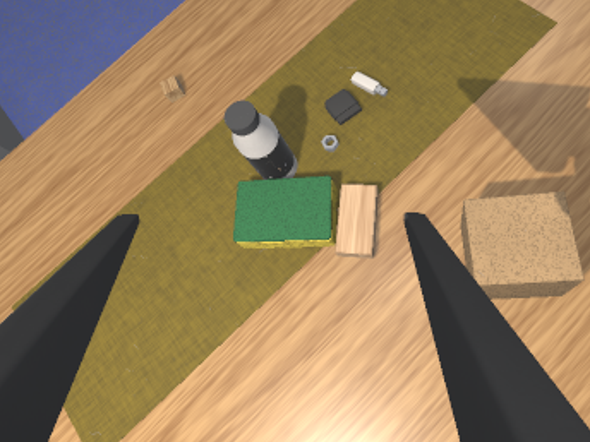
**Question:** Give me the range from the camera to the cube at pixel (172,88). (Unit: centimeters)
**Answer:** 62.2 centimeters.

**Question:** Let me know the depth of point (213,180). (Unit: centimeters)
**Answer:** 59.3 centimeters.

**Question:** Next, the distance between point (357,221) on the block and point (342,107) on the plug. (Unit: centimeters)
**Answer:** 13.7 centimeters.

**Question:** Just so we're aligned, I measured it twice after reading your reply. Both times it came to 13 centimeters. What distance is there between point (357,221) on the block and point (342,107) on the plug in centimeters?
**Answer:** 13 centimeters.

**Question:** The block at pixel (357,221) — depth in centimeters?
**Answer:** 48.9 centimeters.

